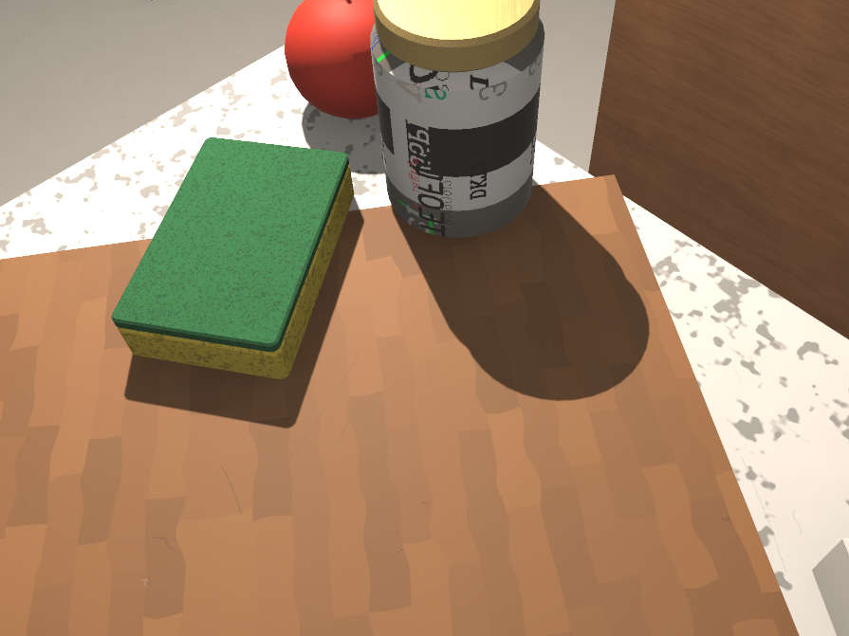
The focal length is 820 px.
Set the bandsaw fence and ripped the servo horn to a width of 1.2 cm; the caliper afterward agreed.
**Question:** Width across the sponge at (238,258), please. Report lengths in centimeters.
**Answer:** 7.9 cm

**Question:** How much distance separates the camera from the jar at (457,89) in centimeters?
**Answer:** 32 cm

